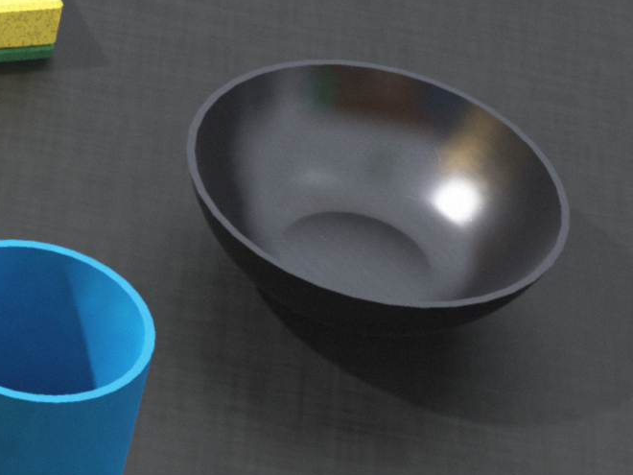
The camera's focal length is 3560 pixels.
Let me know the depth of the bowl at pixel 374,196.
Approximately 1.36 metres
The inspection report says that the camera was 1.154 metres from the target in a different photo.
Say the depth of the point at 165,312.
Approximately 1.289 metres
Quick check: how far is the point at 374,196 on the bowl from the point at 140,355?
Approximately 0.273 metres
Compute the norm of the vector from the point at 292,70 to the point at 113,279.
Approximately 0.25 metres
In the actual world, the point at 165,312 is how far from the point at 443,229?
Approximately 0.124 metres
